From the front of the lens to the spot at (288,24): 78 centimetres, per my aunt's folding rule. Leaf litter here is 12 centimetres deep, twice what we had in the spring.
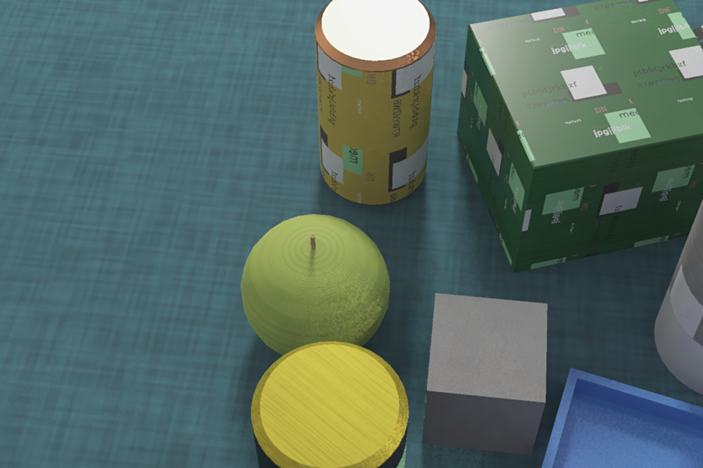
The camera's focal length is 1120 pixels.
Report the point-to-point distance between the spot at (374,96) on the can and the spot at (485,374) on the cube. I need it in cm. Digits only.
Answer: 16.1
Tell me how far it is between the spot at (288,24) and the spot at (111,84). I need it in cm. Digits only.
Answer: 12.9
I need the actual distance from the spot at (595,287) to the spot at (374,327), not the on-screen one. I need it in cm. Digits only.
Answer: 14.1
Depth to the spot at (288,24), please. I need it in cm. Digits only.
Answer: 78
